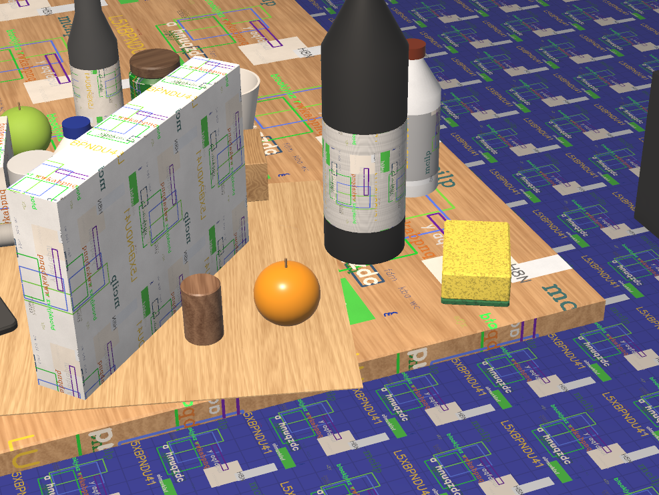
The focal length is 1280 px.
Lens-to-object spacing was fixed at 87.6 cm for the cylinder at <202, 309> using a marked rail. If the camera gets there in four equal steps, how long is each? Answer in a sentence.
That would be 21.9 cm.

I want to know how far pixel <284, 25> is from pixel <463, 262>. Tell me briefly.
54.1 cm

